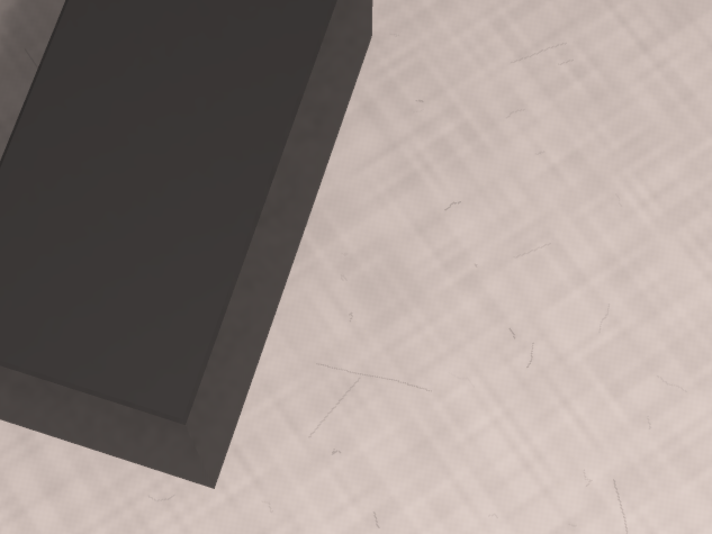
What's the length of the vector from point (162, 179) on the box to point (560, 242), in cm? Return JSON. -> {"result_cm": 11.3}
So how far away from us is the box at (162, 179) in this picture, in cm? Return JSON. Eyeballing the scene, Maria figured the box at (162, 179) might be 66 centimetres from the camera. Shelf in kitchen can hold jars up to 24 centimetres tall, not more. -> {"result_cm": 34.8}
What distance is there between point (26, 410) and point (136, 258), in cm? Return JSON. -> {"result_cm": 5.8}
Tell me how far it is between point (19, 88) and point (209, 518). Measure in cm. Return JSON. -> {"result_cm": 11.5}
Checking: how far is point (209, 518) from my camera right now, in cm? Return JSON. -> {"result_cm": 40.2}
